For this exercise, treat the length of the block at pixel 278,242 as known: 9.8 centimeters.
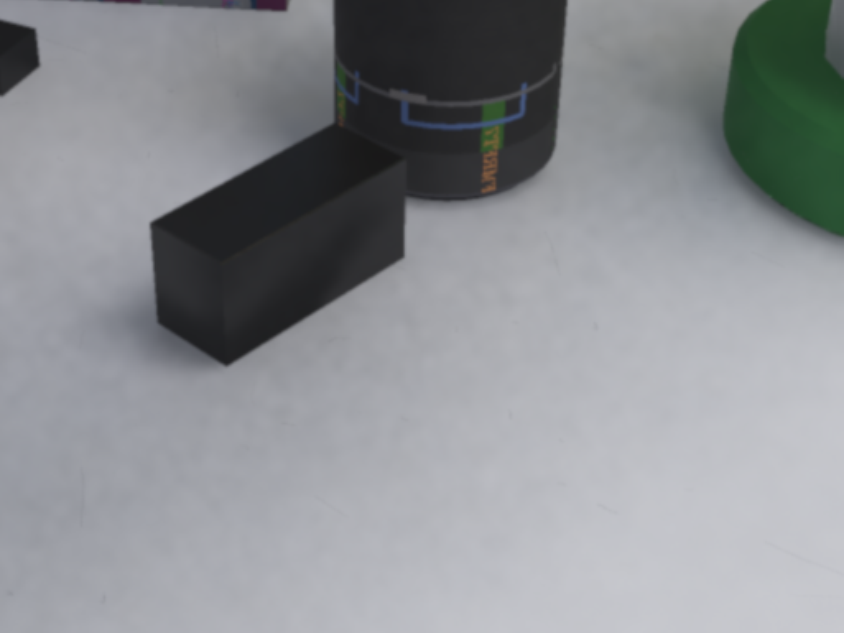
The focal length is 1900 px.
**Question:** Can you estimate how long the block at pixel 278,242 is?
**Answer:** That's given as 9.8 centimeters.

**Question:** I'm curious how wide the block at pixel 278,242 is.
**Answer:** 5.3 centimeters

